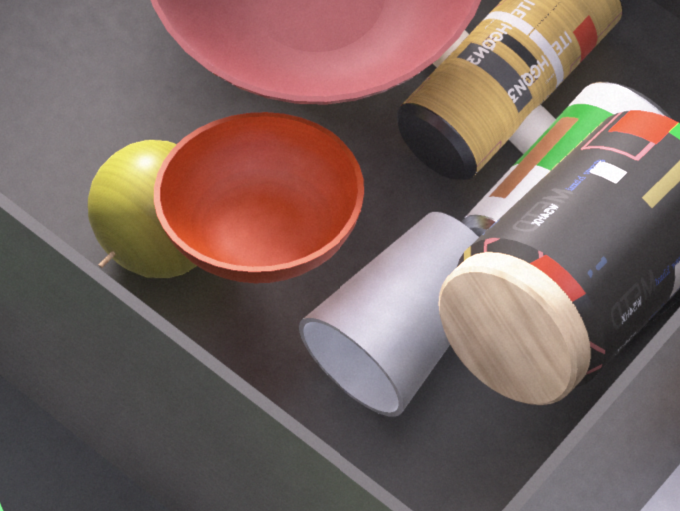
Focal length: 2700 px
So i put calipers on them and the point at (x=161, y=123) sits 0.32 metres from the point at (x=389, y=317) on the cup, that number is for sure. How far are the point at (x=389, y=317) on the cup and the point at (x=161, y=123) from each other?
0.32 metres
